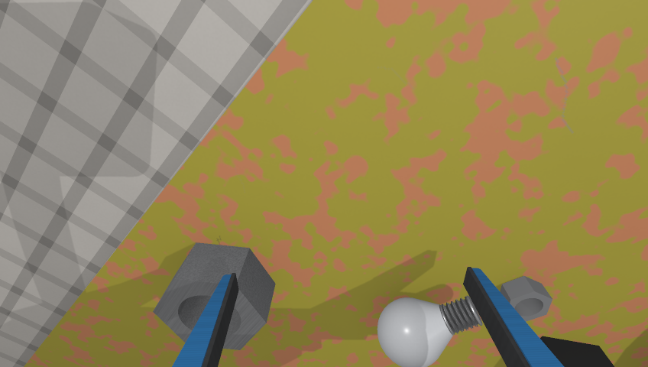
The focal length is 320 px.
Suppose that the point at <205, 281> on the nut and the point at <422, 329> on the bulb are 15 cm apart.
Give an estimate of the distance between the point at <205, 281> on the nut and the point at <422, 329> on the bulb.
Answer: 15 cm
